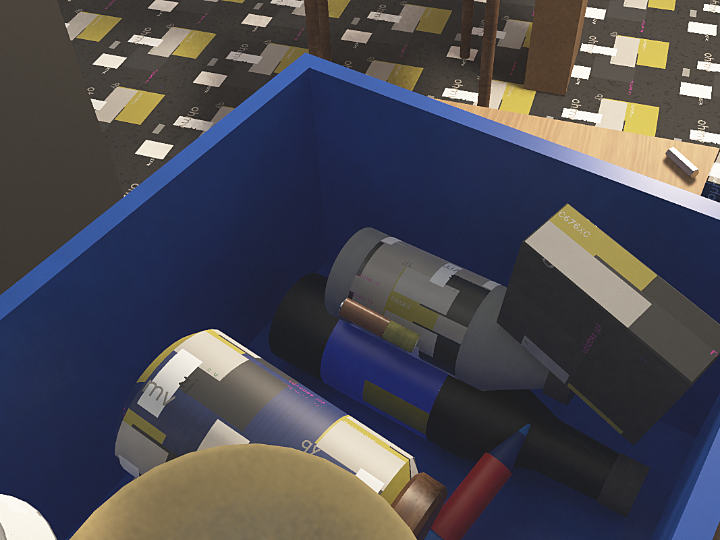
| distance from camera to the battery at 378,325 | 42 cm |
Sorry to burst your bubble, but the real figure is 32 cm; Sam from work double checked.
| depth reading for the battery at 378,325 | 32 cm |
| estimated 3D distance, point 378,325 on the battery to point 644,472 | 12 cm |
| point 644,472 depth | 32 cm |
